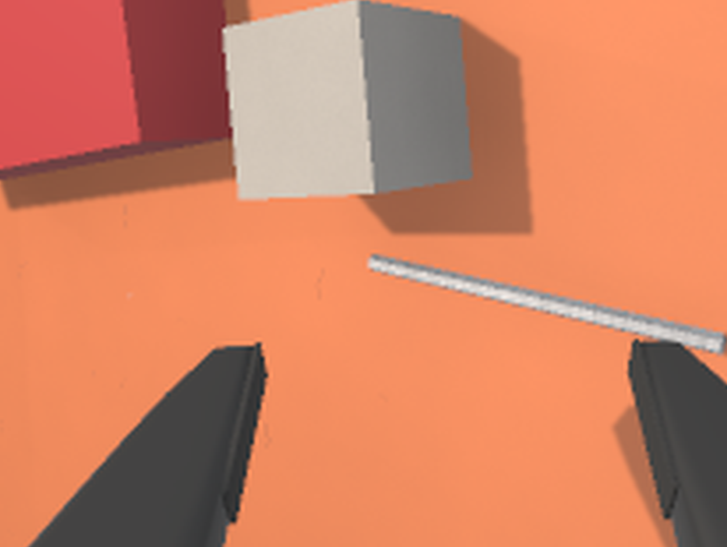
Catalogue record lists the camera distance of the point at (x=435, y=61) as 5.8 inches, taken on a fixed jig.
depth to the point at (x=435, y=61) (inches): 5.8
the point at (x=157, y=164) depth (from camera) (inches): 8.6
